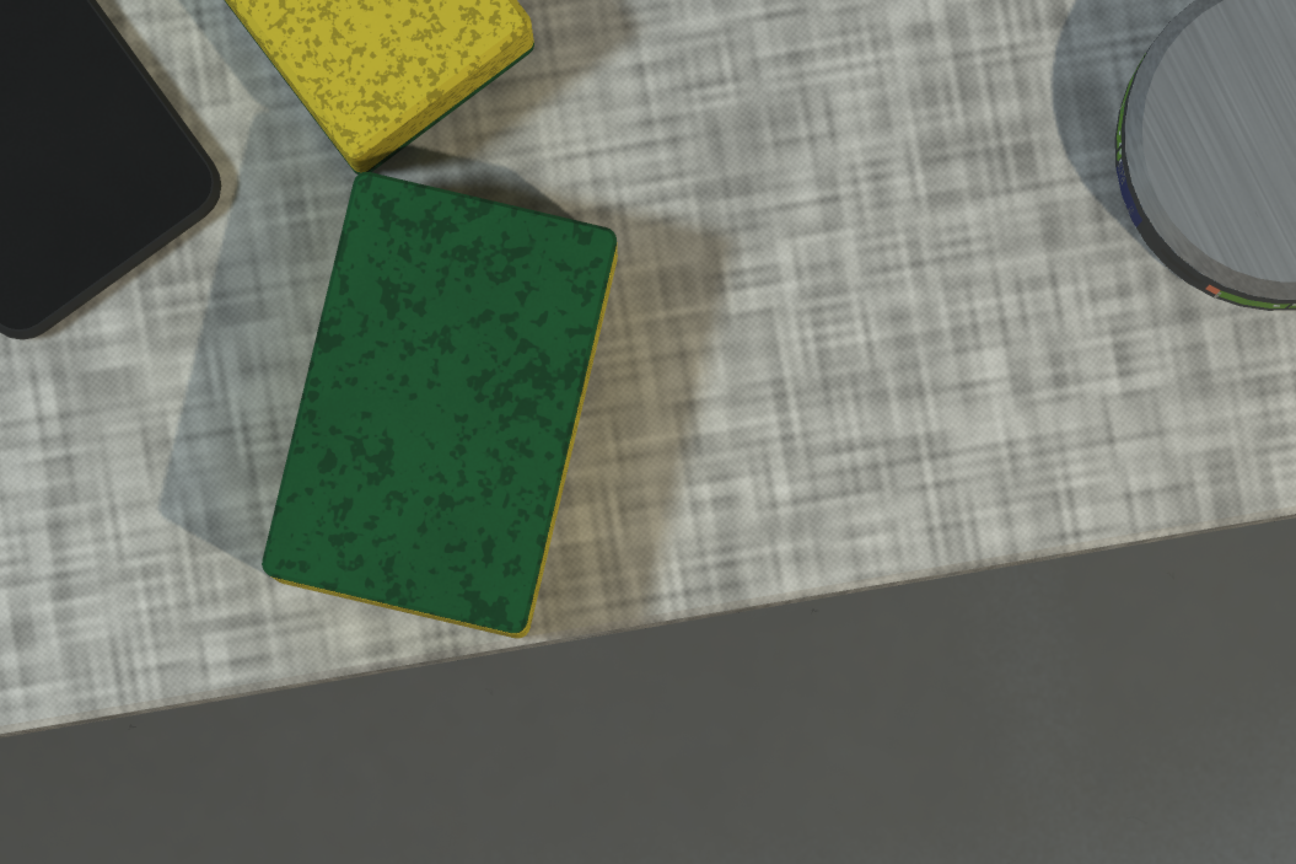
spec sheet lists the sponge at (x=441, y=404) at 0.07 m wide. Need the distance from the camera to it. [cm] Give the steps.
True span = 7.0 cm (from the question)
Endpoints: (307, 373), (575, 436)
Apparent span = sqrt((575 - 307)^2 + (436 - 373)^2) = 275 px
Focal length ≈ 4830 px
Distance = focal length * true span / apparent span = 4830 * 7.0 / 275 = 122.9 cm
